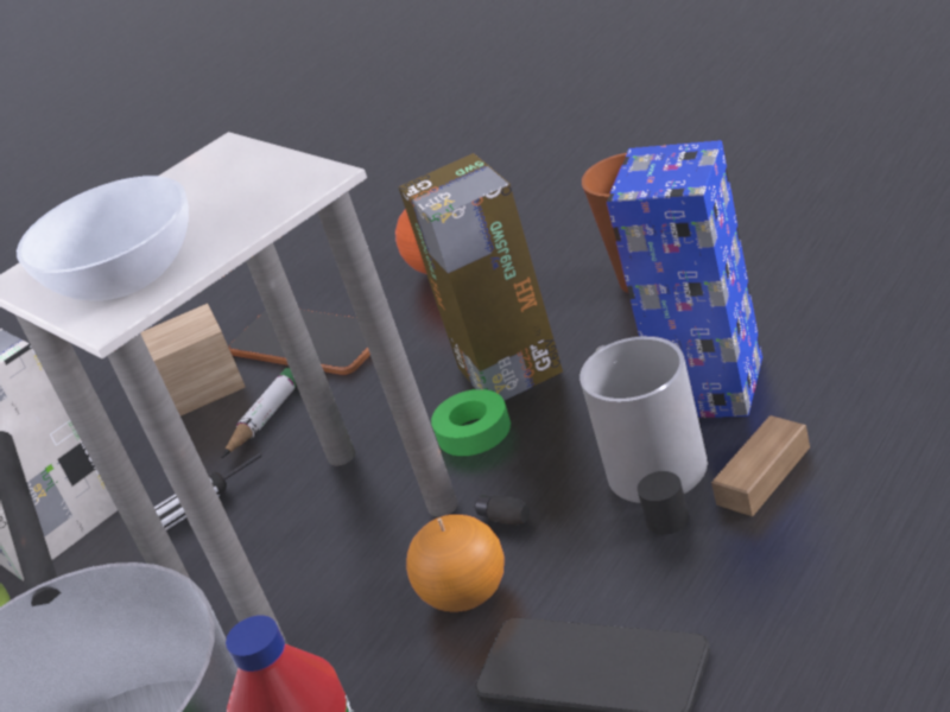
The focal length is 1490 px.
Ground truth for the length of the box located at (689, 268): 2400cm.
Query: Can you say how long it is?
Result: Roughly 21.2cm. The 2400cm figure must have the wrong number or unit.
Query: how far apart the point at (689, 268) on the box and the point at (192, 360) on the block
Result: 48.3cm.
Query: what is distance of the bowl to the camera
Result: 97cm.
